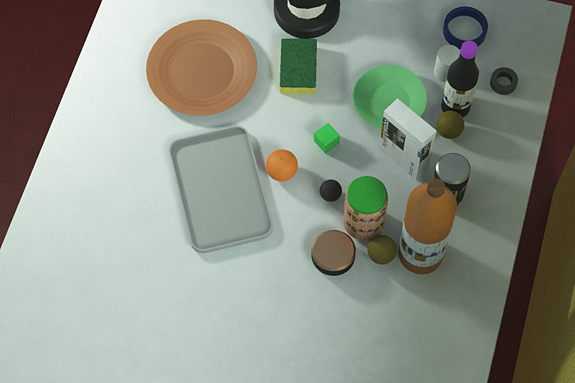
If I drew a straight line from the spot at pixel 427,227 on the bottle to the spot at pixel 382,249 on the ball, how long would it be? 0.19 m
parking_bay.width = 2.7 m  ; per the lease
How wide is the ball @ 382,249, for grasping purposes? 0.06 m
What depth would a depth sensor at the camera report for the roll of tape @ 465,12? 2.63 m
